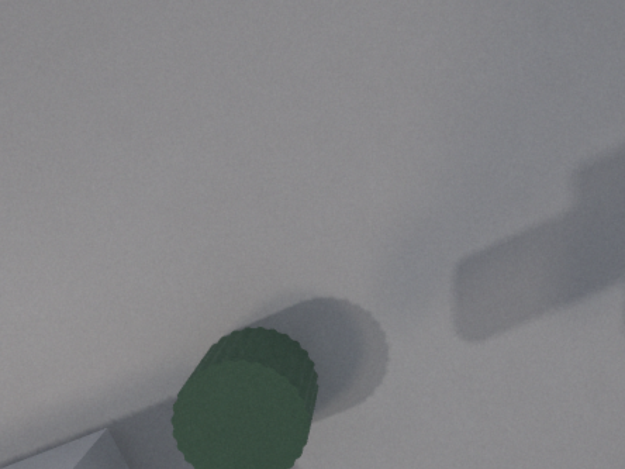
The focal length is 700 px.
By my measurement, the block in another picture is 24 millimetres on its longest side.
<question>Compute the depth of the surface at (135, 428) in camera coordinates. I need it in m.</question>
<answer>0.177 meters</answer>
